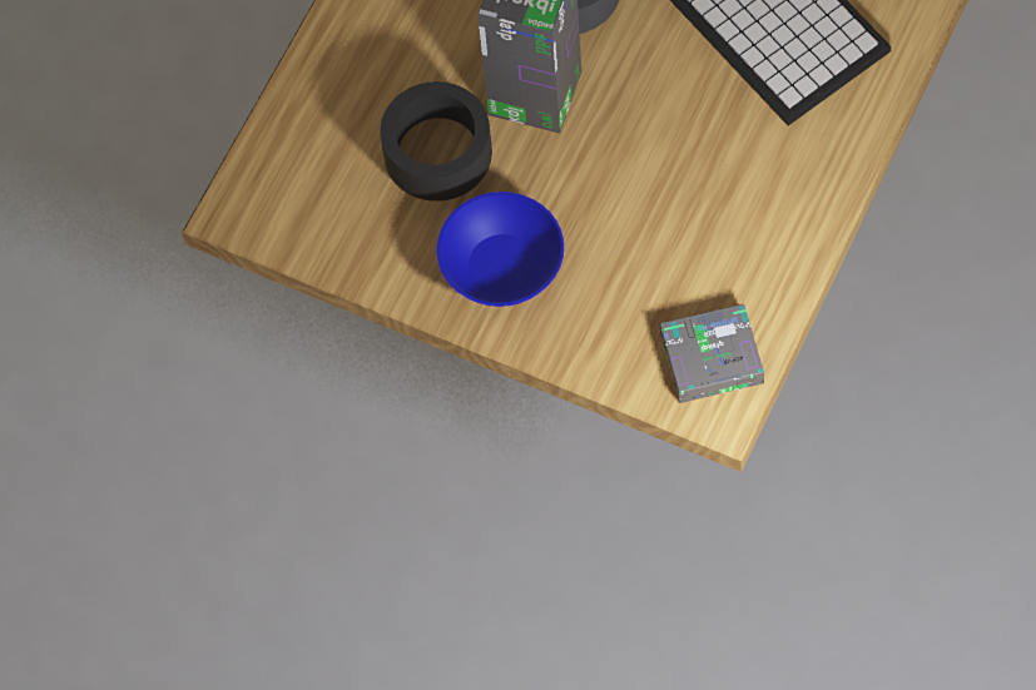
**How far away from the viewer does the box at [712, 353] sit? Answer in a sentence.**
The distance between the lens and the box at [712, 353] is 368 cm.

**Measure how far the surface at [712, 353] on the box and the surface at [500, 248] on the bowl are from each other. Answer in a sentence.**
In the real scene, the surface at [712, 353] on the box and the surface at [500, 248] on the bowl are separated by 23 cm, point to point.

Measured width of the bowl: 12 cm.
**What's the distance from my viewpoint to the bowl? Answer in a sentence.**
The depth at the bowl is 388 cm.

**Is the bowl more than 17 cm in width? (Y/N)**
N

